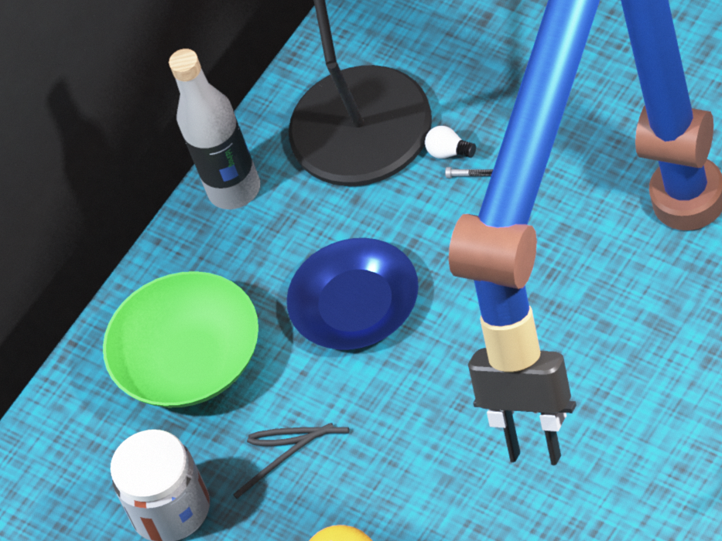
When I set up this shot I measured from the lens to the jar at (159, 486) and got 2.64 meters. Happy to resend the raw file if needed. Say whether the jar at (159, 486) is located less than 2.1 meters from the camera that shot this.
No.
